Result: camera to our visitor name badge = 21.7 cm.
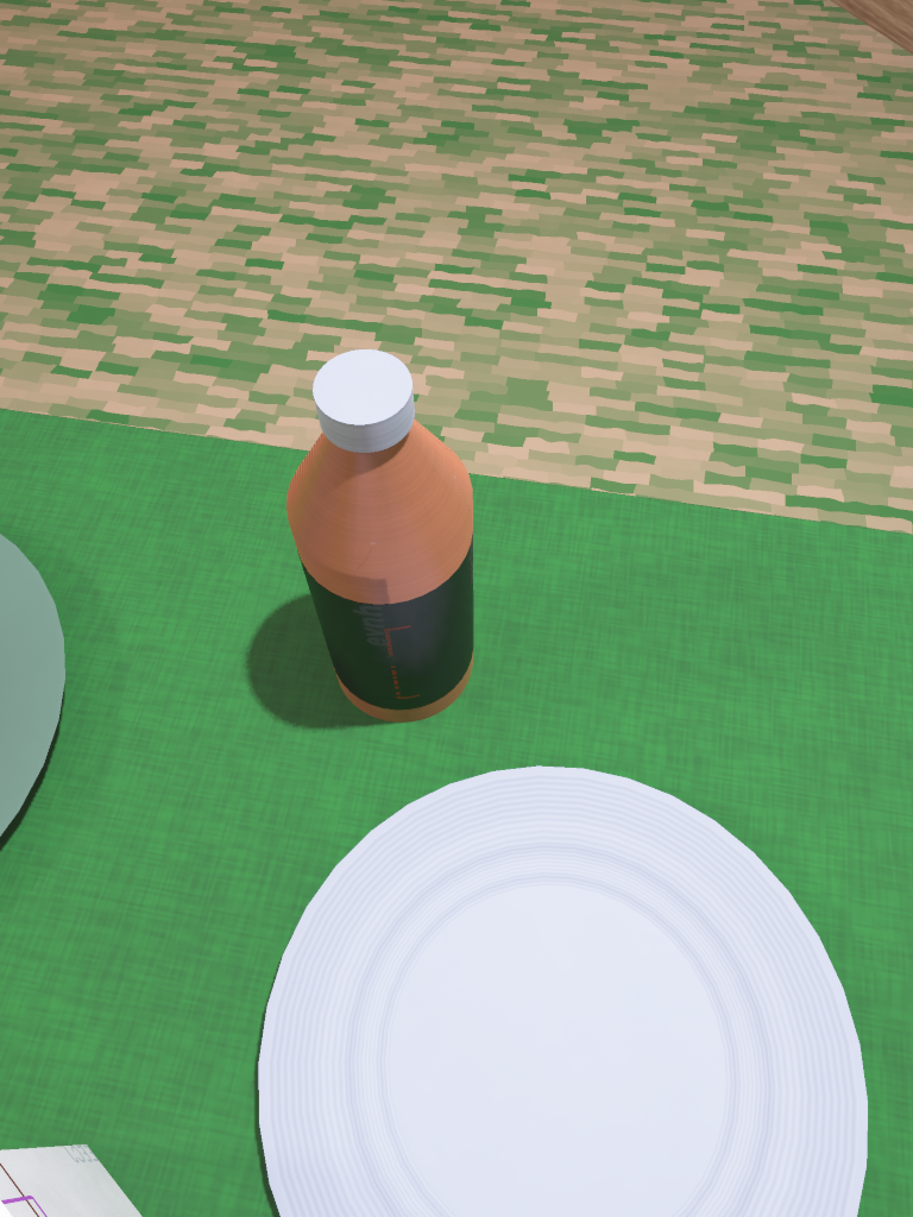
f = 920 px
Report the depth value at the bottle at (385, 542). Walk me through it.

True size ≈ 6.3 cm
Edges: (293, 536), (472, 536)
Size in the image = 472 − 293 = 179 px
Distance = focal length × true size ÷ size in the image = 920 × 6.3 ÷ 179 = 32.4 cm
